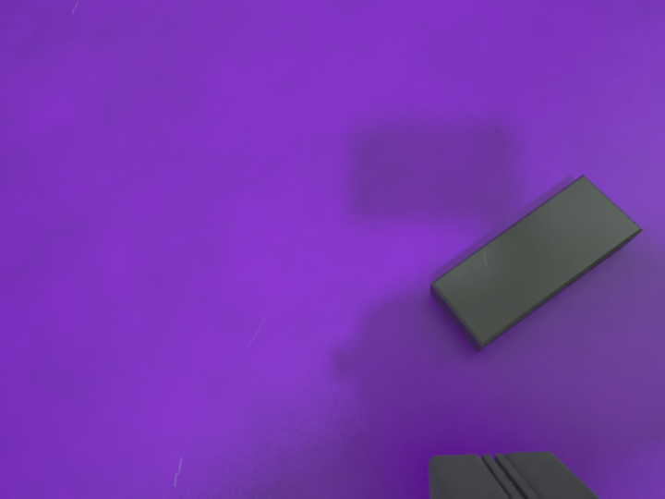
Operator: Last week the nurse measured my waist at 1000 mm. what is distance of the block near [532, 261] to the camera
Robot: Maybe 175 mm.
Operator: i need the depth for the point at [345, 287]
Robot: Estimated at 203 mm.
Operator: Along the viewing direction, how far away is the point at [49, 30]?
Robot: 291 mm or so.
